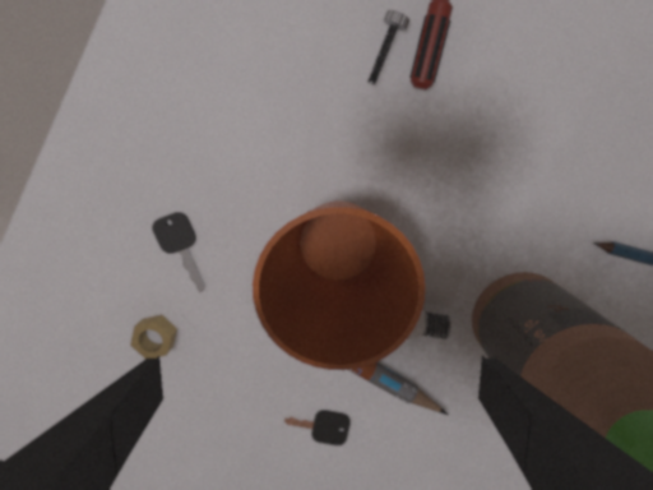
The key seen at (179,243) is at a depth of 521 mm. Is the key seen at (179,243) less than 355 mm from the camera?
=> No
